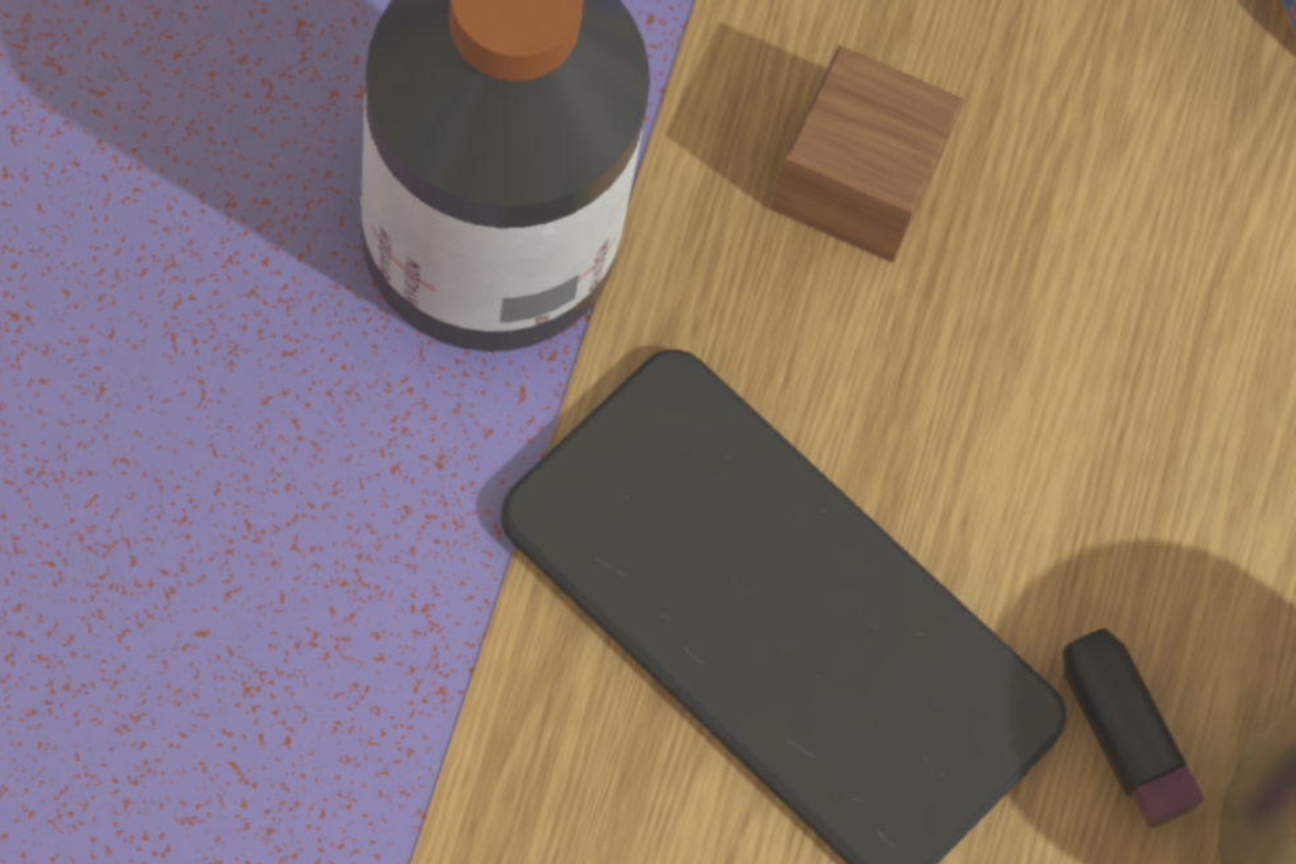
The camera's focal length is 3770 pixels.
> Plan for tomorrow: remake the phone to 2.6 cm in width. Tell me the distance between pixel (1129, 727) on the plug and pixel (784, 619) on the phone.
8.9 cm
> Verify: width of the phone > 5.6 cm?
Yes
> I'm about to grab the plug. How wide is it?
1.7 cm
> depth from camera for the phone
94.1 cm
